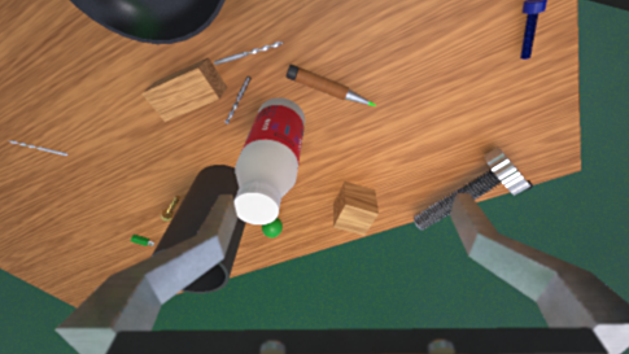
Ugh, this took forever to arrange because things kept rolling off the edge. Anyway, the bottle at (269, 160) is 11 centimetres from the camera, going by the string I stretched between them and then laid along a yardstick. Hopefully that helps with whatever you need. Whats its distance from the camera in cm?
11 centimetres

